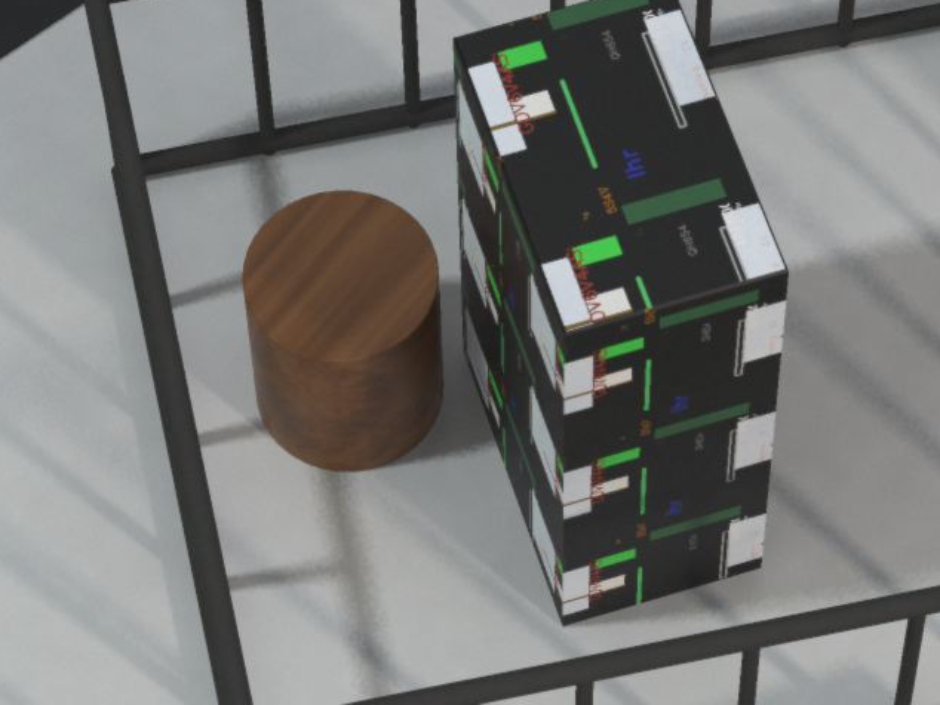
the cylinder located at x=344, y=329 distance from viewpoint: 133 centimeters.
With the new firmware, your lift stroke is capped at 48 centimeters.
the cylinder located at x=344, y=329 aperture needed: 6 centimeters.
